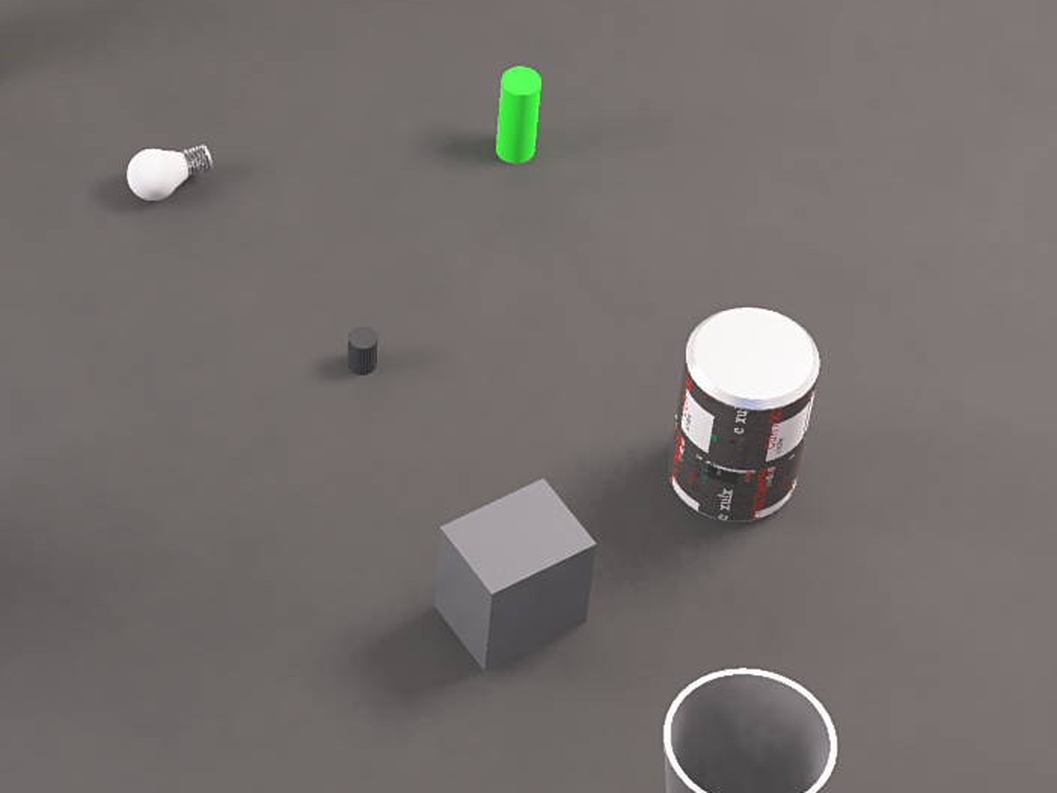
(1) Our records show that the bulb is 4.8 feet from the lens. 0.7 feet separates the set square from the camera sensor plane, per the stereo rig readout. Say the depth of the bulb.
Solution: 4.8 feet.
